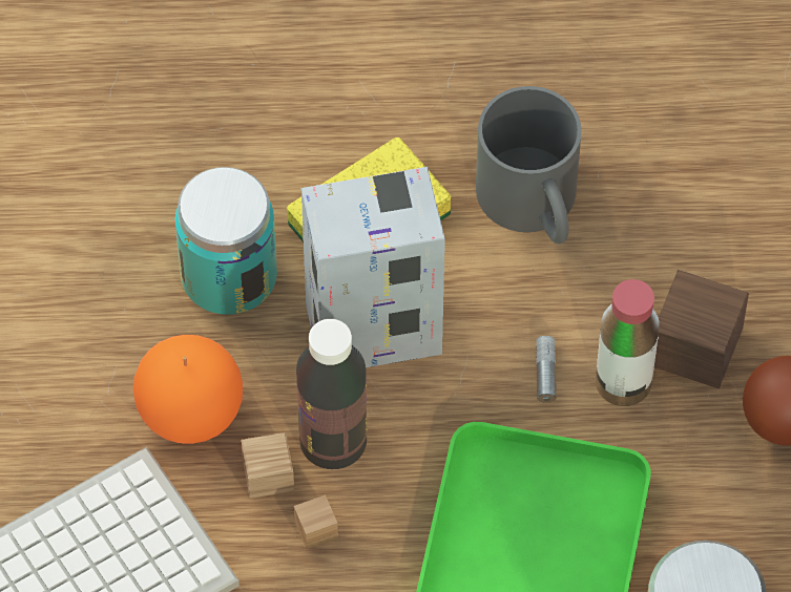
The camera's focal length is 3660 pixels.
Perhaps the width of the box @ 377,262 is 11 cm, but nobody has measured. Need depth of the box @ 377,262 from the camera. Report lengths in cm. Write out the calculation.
Actual span: about 10.6 cm
Edges: (305, 282), (444, 259)
Apparent span = sqrt((444 - 305)^2 + (282 - 259)^2) = 141 px
Depth = focal length * actual span / apparent span = 3660 * 10.6 / 141 = 275.1 cm
